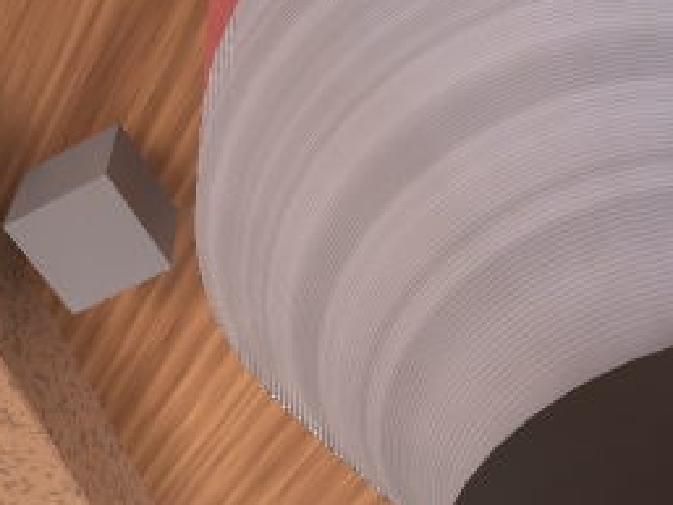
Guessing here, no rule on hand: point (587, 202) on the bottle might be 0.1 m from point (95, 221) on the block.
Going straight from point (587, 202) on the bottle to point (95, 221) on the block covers 0.13 m.
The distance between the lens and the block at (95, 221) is 0.17 m.
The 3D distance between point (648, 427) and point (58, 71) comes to 0.16 m.
